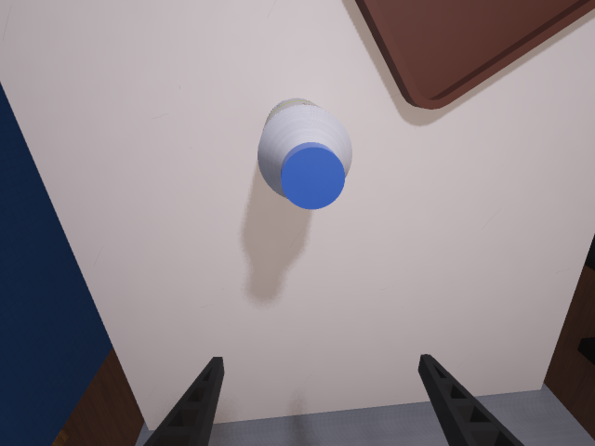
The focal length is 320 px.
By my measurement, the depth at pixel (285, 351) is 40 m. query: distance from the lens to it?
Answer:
40 m can't be right. It looks like about 40 cm.
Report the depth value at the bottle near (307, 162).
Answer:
approximately 14 cm
